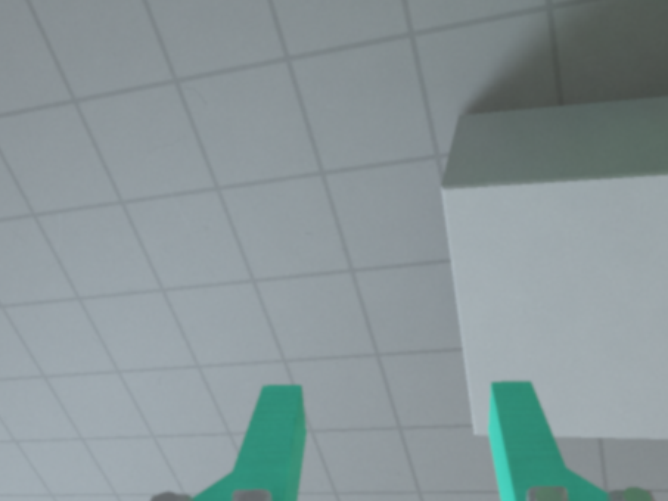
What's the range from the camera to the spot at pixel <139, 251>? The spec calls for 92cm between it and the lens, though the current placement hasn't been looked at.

32.1cm

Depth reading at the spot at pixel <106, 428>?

39.2cm

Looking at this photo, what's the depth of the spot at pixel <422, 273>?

29.2cm

